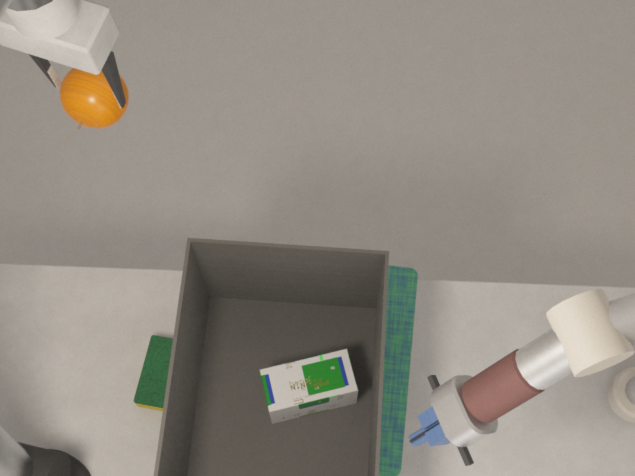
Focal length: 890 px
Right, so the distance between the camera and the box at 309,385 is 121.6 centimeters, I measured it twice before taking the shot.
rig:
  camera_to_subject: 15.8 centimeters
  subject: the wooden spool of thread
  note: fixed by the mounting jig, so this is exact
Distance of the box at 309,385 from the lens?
121.6 centimeters.

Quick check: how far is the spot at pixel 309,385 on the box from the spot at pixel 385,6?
145.6 centimeters.

